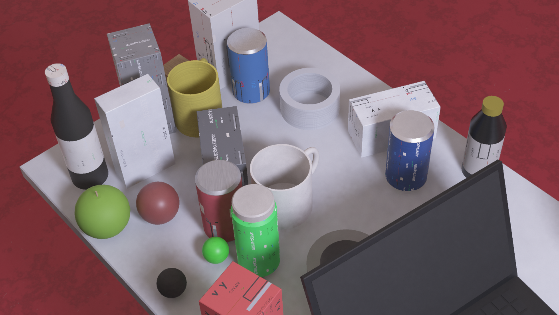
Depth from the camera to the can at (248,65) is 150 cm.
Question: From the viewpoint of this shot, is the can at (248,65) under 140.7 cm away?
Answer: No.

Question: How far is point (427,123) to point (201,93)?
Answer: Approximately 39.6 cm.

